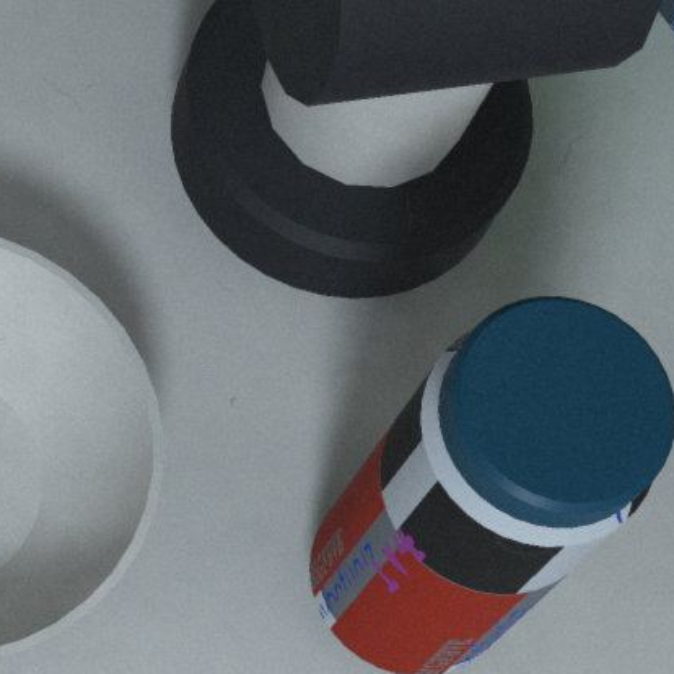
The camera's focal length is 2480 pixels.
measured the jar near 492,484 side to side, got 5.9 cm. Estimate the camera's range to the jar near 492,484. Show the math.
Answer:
Actual span ≈ 5.9 cm (from the question)
Opposite edges: (405, 404), (570, 568)
Span in the image = √((570 - 405)² + (568 - 404)²) = 233 px
Depth = focal length × actual span / span in the image = 2480 × 5.9 / 233 = 62.8 cm
